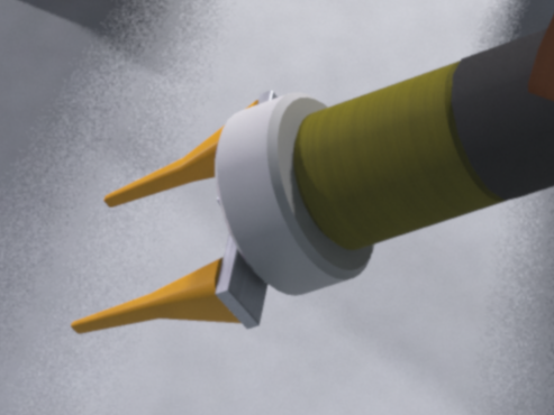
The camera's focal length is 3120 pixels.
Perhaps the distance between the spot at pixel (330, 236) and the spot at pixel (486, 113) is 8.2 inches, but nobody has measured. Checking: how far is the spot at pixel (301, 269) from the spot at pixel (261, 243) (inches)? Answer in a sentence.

They're about 0.7 inches apart.

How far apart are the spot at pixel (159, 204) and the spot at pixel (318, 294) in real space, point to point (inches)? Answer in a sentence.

That's roughly 3.3 inches.

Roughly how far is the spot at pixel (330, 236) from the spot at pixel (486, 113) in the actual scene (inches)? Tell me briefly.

Approximately 3 inches.

